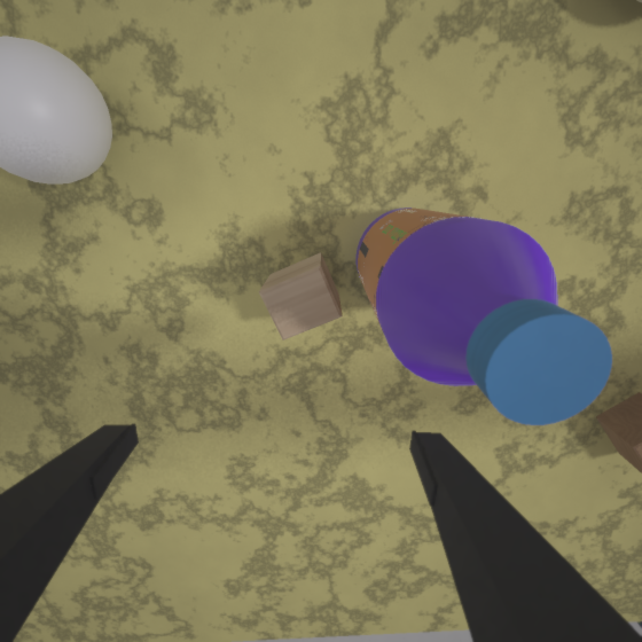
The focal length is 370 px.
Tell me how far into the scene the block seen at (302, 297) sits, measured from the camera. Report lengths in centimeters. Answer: Roughly 20.6 cm
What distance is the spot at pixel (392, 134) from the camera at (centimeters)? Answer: Roughly 22.4 cm
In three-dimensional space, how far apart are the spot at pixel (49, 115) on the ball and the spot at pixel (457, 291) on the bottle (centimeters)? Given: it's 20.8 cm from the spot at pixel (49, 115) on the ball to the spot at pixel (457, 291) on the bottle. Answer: 20.8 cm
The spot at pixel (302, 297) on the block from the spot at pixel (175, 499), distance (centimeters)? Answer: Roughly 24.6 cm
